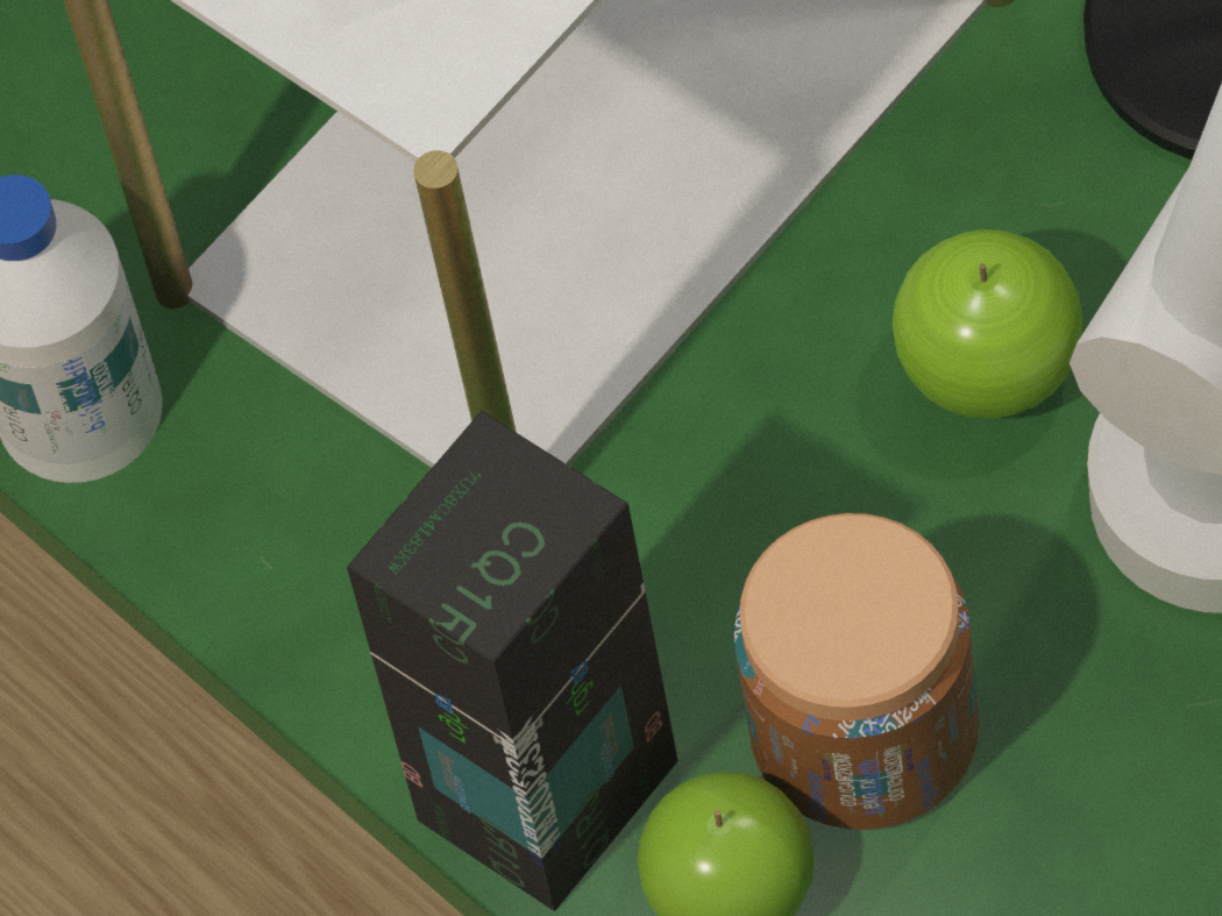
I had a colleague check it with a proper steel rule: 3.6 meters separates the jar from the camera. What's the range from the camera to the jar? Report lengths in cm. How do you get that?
Distance = 360.0 cm (given)
Answer: 360.0 cm
